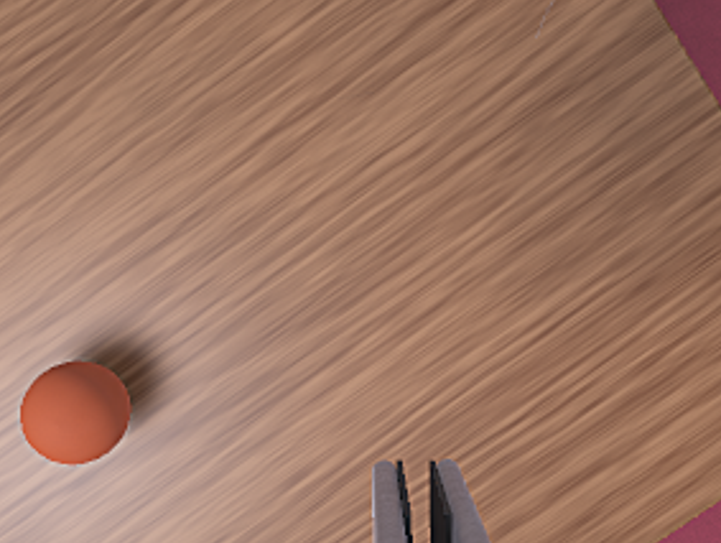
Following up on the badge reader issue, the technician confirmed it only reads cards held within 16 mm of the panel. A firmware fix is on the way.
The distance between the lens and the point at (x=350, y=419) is 293 mm.
